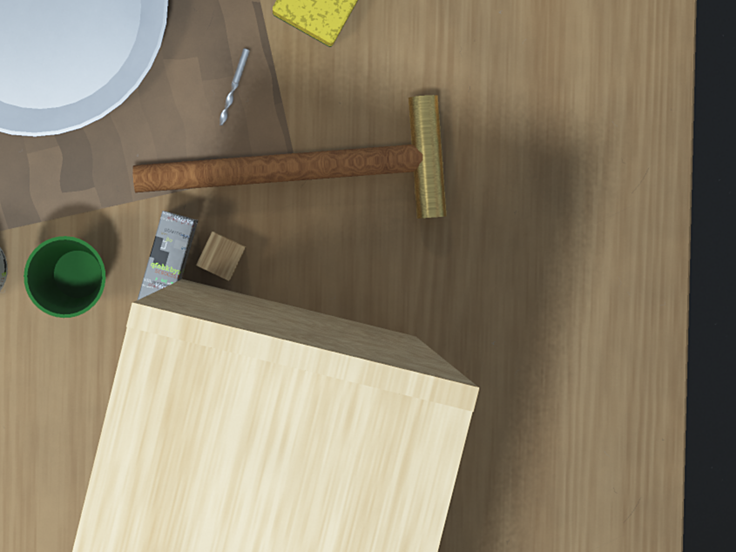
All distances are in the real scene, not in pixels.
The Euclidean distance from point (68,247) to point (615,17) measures 54 centimeters.
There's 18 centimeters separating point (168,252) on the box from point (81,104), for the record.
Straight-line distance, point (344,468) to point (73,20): 74 centimeters.
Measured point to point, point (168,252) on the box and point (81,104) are 18 centimeters apart.
